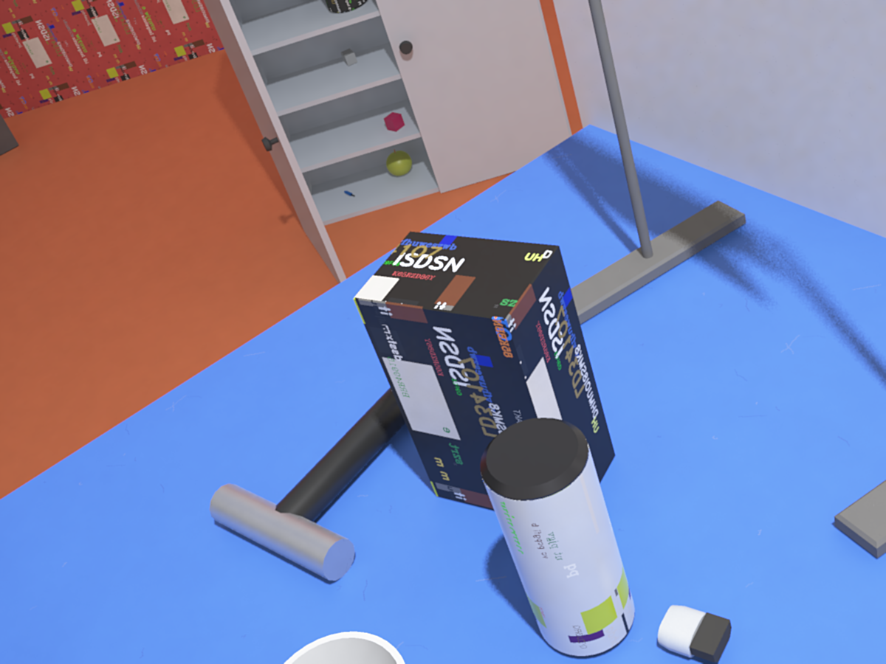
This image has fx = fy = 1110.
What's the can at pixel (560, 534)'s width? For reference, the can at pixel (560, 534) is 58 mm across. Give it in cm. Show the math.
True size = 5.8 cm, as given
Answer: 5.8 cm
